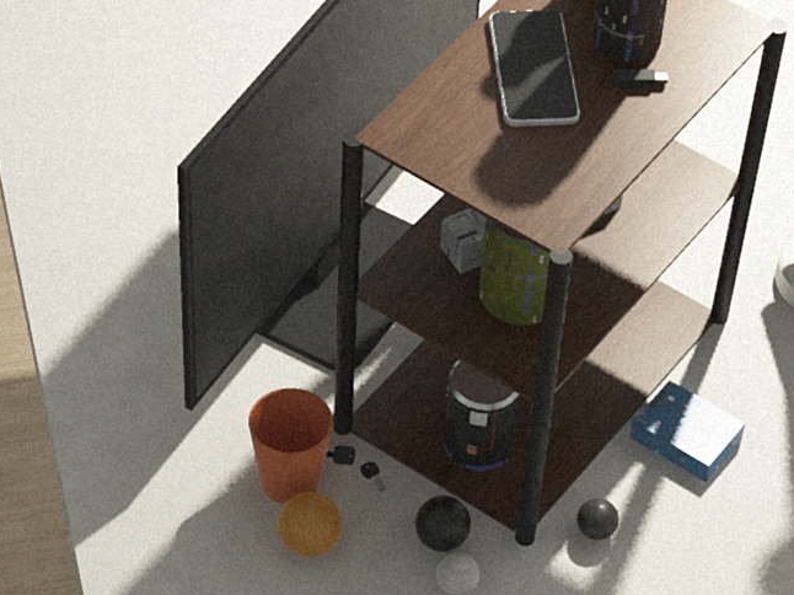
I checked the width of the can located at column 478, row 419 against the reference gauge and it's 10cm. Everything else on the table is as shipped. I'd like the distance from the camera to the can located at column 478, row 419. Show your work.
Actual span = 10.0 cm, as given
Edges: (445, 413), (516, 421)
Span in pixels = √((516 - 445)² + (421 - 413)²) = 71 px
Focal length ≈ 2840 px
Depth = focal length · actual span / span in pixels = 2840 · 10.0 / 71 = 400.0 cm
